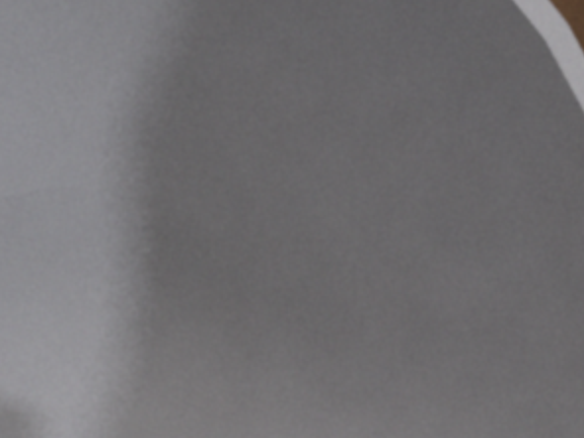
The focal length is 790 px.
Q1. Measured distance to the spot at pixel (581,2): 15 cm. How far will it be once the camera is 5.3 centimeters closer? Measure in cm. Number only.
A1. 9.7

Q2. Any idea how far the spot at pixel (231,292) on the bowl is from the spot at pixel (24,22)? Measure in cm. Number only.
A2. 5.7

